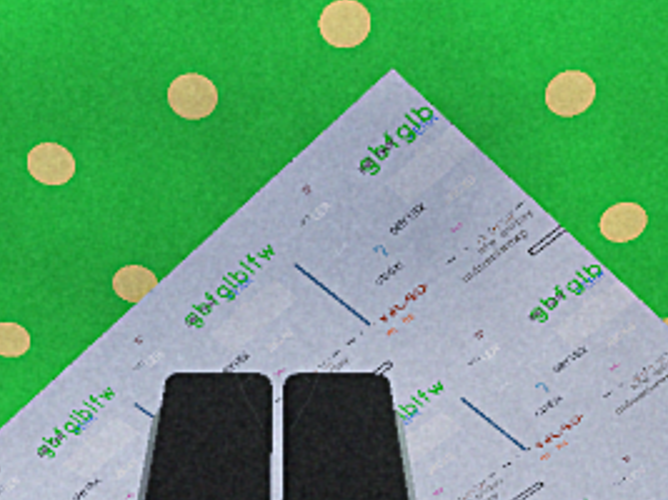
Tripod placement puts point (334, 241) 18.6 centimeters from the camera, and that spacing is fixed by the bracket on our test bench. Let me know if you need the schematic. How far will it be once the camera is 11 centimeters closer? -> Going by the figure you gave, it's 7.6 centimeters.
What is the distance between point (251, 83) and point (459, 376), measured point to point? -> I get 8 centimeters.
